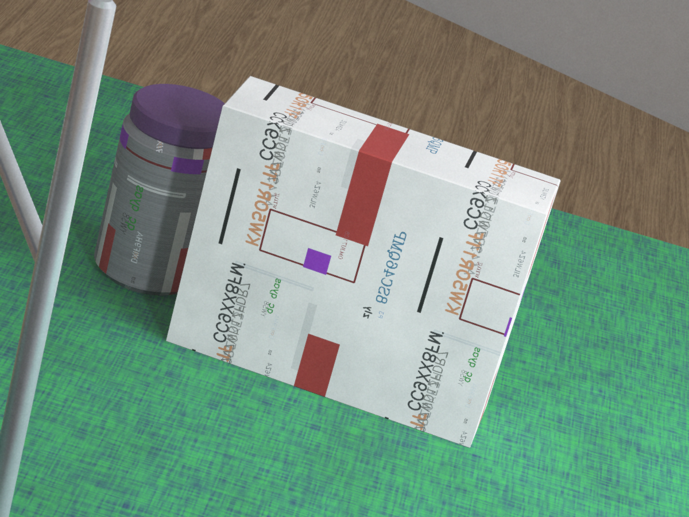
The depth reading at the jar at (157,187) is 1288 millimeters.
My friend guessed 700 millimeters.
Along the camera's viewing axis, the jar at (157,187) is 1288 millimeters out.
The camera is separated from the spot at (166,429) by 1194 millimeters.
